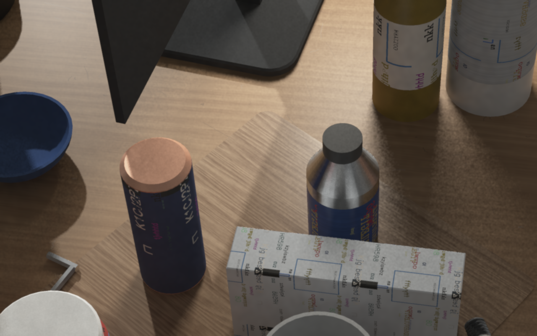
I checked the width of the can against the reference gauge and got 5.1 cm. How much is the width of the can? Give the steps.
Actual span ≈ 5.1 cm, as given
Answer: 5.1 cm
